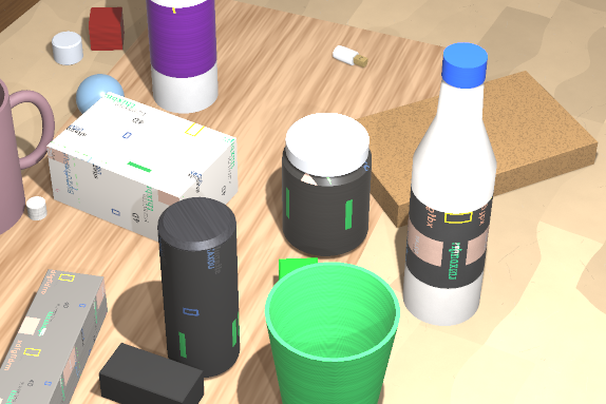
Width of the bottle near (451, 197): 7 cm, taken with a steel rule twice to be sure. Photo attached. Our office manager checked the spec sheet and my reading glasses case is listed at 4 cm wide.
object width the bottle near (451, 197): 7 cm.
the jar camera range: 121 cm.
